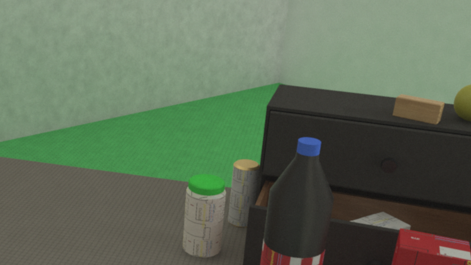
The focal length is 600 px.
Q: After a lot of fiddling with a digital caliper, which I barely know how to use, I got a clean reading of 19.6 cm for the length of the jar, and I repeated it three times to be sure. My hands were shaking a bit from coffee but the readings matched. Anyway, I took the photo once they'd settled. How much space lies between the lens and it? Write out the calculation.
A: True span ≈ 19.6 cm, as given
Endpoints: (200, 257), (207, 174)
Apparent span = √((207 − 200)² + (257 − 174)²) = 83 px
Distance from the camera = focal length × true span ÷ apparent span = 600 × 19.6 ÷ 83 = 141.7 cm
